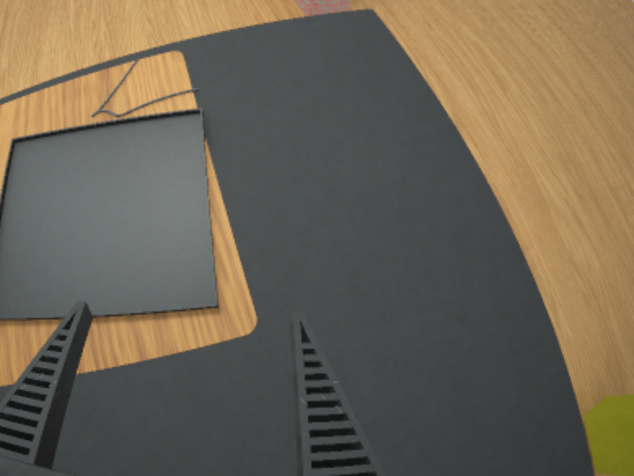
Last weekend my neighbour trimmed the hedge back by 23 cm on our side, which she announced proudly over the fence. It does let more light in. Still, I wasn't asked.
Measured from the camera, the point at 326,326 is 38 cm away.
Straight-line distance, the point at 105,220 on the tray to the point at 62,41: 164 cm.
